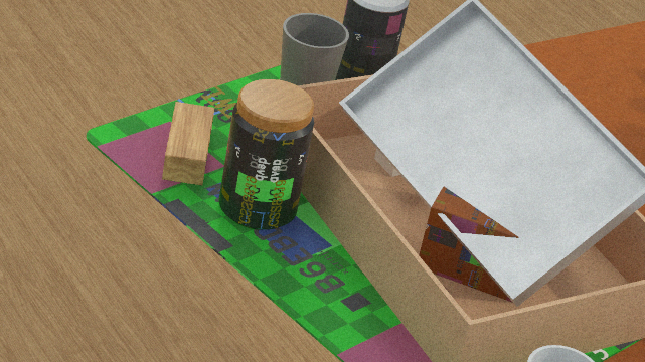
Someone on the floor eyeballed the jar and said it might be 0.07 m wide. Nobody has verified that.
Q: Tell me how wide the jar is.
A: It's about 0.08 m across.
